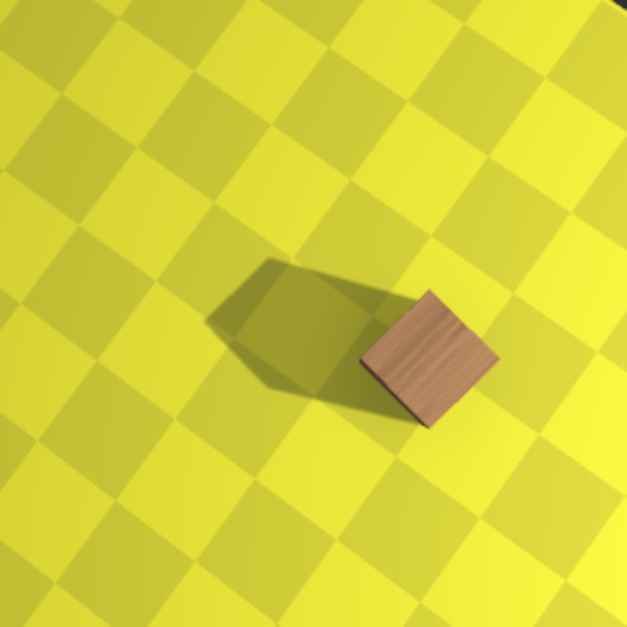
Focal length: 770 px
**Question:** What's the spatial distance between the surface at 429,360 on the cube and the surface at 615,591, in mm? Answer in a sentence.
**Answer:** The vector from the surface at 429,360 on the cube to the surface at 615,591 has a length of 169 millimeters.

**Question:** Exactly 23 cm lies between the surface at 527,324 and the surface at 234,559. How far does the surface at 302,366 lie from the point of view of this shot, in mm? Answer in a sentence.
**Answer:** Relative to the camera, the surface at 302,366 sits at a depth of 474 millimeters.

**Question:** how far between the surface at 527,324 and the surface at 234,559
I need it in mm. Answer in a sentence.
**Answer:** The vector from the surface at 527,324 to the surface at 234,559 has a length of 230 millimeters.

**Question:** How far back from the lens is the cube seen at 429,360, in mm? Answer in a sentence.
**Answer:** The depth of the cube seen at 429,360 is 416 millimeters.

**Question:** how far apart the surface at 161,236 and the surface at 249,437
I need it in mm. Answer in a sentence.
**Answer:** As the crow flies, the surface at 161,236 to the surface at 249,437 is 139 millimeters.

